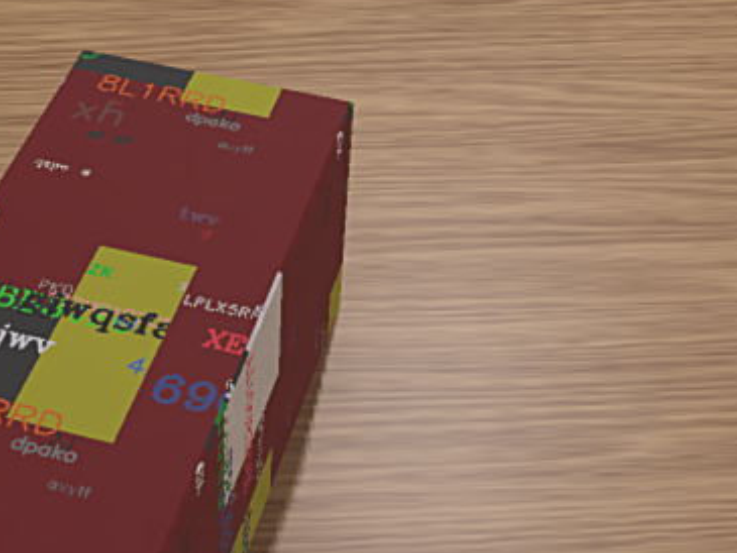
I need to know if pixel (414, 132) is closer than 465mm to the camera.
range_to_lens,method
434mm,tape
yes
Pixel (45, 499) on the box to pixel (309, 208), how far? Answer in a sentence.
The 3D distance between pixel (45, 499) on the box and pixel (309, 208) comes to 86mm.
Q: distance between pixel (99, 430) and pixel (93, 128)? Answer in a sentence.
A straight line from pixel (99, 430) to pixel (93, 128) would be 82mm long.
